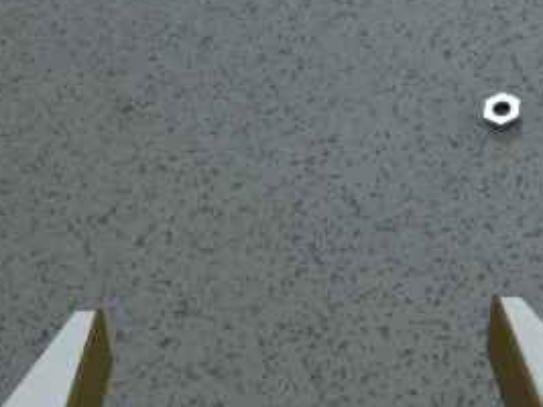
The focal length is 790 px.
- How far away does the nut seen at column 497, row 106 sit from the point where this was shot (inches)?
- ~15.8 inches.
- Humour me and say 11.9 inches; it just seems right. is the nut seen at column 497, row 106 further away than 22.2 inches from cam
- Nope.
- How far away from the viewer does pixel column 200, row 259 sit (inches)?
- ~16.6 inches.
